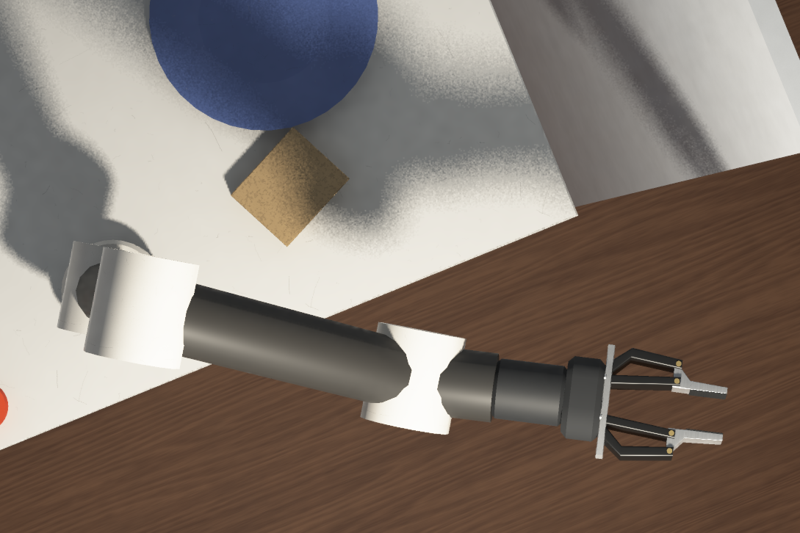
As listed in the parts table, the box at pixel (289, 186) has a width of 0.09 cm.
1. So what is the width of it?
Roughly 0.09 m. The 0.09 cm figure must have the wrong number or unit.
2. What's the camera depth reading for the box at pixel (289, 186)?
around 1.98 m
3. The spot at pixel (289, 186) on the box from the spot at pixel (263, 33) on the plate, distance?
around 0.16 m
